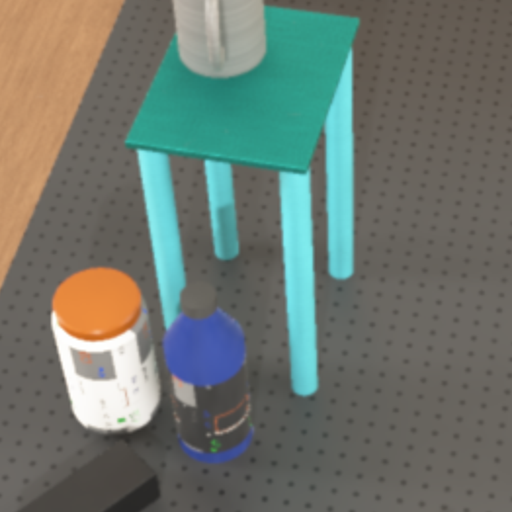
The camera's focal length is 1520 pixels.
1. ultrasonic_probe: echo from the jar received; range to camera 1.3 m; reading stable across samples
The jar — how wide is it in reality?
0.08 m.
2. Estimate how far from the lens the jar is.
1.3 m.
